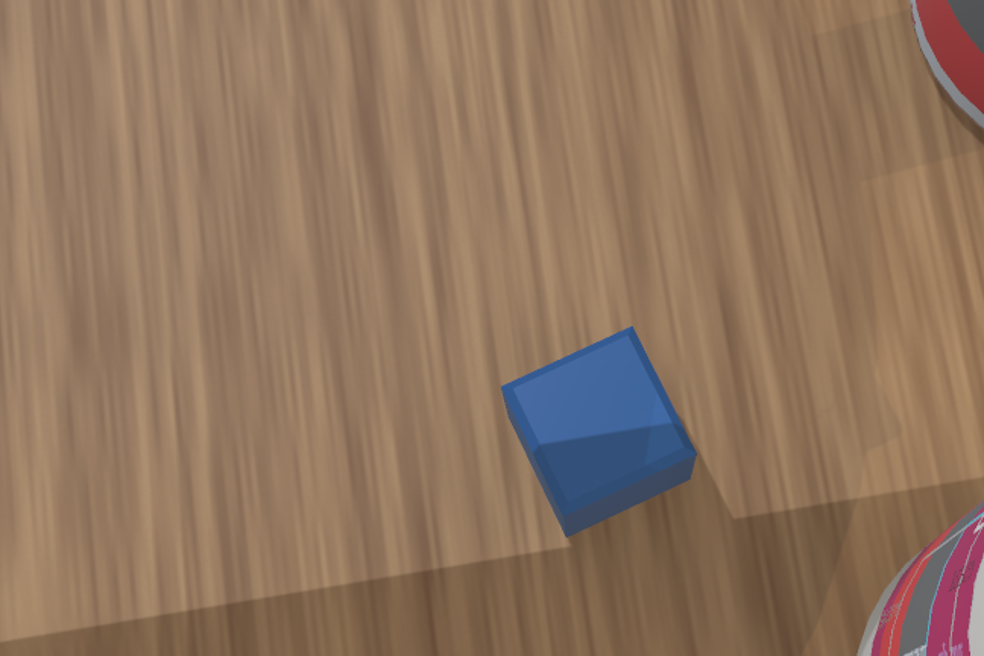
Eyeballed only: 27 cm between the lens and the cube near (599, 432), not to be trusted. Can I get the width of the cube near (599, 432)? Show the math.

Depth: about 23.8 cm
Edge pixels: (530, 464), (667, 398)
Apparent size = sqrt((667 - 530)^2 + (464 - 398)^2) = 152 px
Focal length: about 1560 px
True size = depth * apparent size / focal length = 23.8 * 152 / 1560 = 2.3 cm
